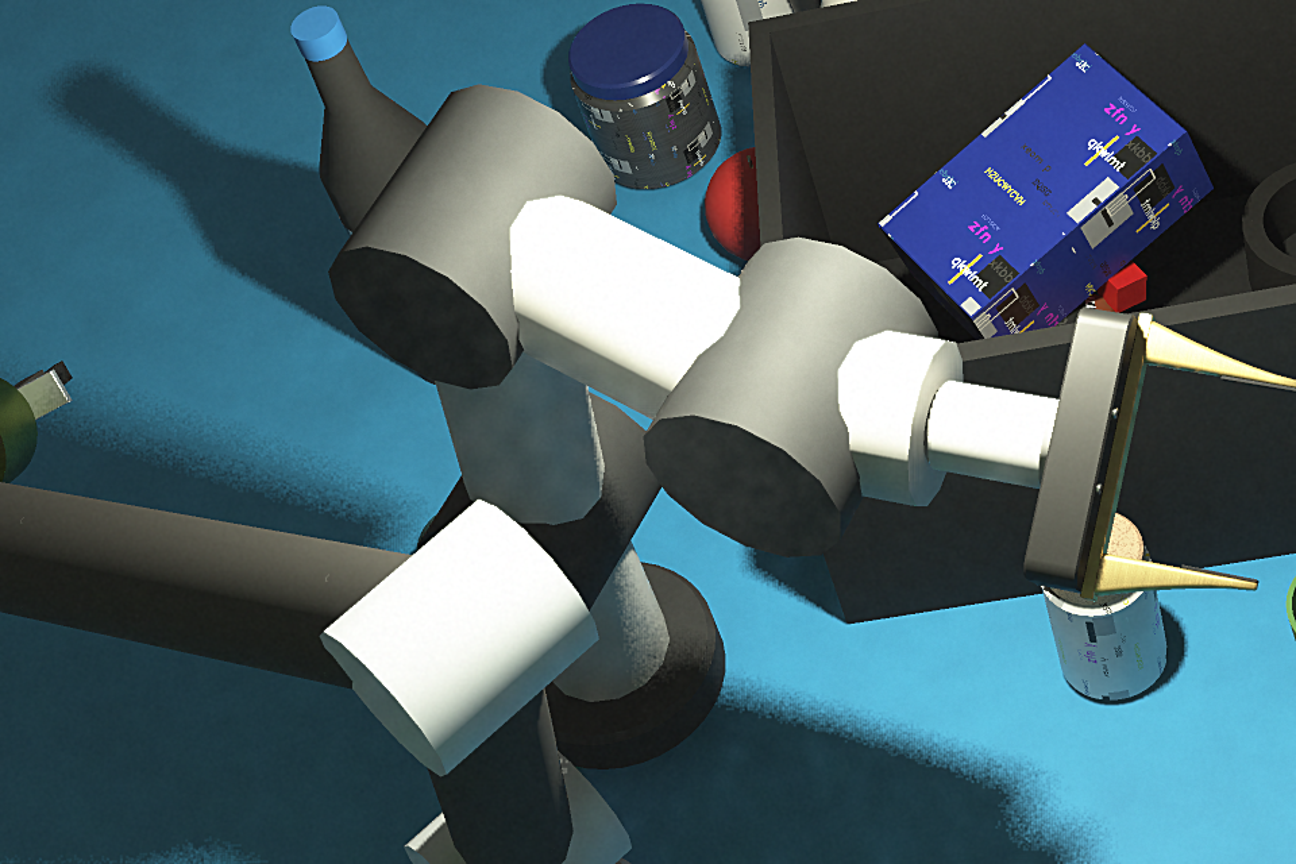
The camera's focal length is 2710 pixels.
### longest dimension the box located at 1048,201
17 cm.

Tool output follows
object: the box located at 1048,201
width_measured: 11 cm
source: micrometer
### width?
11 cm wide.

